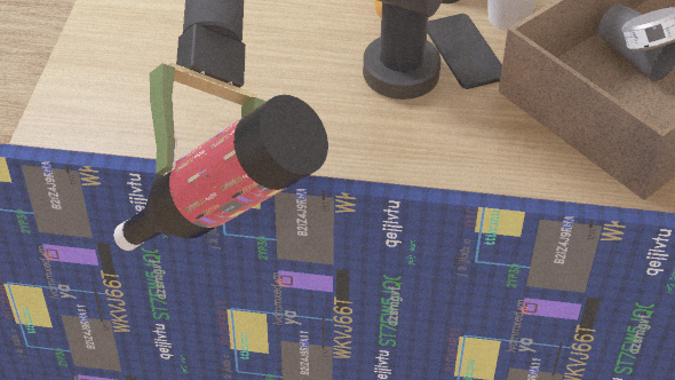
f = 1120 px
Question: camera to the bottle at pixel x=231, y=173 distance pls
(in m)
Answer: Approx. 0.999 m

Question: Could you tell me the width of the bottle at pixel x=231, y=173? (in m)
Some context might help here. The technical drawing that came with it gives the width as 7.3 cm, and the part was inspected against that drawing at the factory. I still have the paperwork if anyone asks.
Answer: 0.073 m

